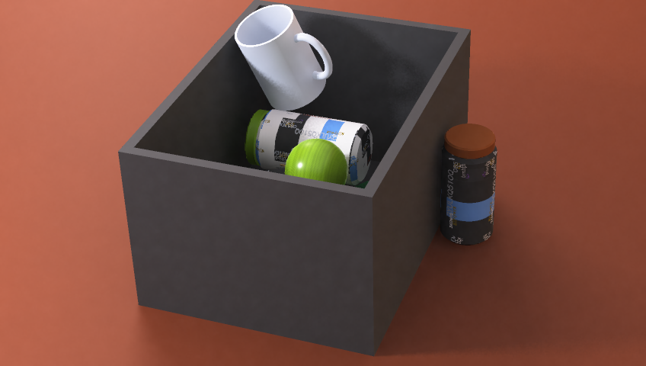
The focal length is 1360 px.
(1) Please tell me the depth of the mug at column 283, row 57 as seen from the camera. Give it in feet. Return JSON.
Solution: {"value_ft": 5.6}
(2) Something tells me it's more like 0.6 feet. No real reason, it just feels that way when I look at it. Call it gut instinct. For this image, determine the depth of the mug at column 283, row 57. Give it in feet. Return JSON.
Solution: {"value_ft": 5.6}
